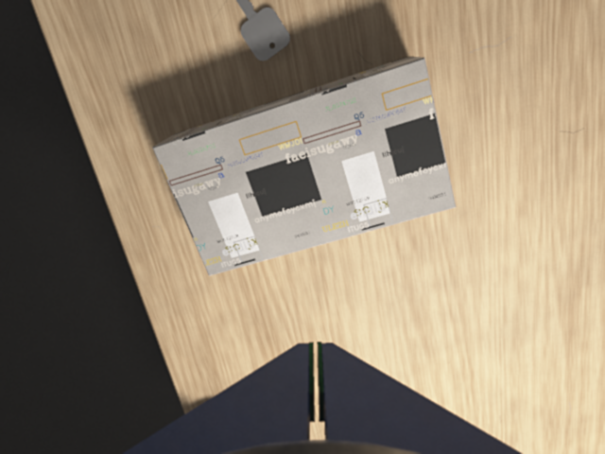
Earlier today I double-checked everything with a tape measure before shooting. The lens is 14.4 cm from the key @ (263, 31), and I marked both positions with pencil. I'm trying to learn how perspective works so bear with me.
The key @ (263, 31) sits 14.4 cm from the camera.
